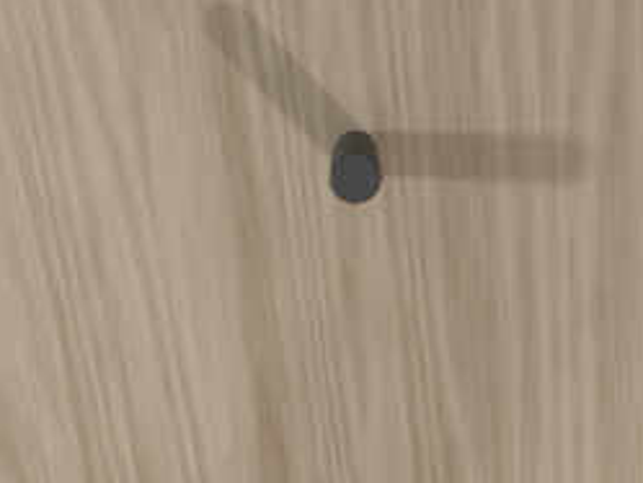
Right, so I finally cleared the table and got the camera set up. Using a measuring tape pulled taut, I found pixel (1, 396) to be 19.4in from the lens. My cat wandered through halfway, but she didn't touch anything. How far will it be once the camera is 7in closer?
12.4in

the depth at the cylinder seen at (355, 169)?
about 15in

